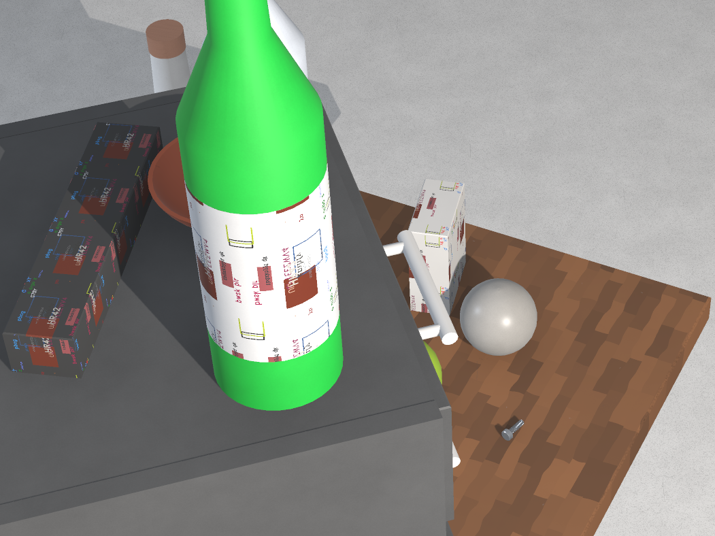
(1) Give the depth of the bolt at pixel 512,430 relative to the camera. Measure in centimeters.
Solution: Around 151.6 cm.
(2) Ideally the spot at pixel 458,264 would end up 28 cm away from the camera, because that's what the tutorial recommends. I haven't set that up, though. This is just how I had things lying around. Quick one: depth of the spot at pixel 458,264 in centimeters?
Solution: Close to 163.4 cm.
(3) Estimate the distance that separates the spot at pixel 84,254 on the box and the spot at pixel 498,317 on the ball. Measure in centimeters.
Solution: Around 53 cm, point to point.
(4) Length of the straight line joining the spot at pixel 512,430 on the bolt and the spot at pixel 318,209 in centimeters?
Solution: Roughly 59.8 cm in a straight line.
